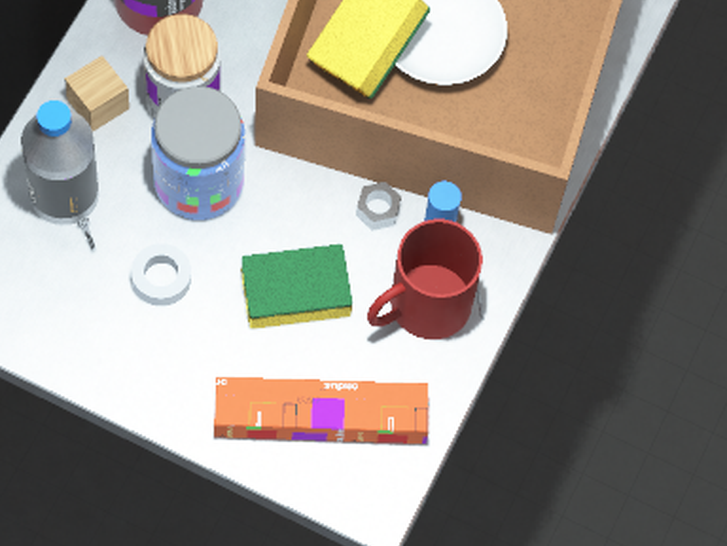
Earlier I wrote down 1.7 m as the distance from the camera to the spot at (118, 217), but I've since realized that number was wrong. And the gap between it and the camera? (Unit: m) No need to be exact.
2.3 m
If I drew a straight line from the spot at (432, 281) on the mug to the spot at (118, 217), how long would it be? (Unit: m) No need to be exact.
0.3 m
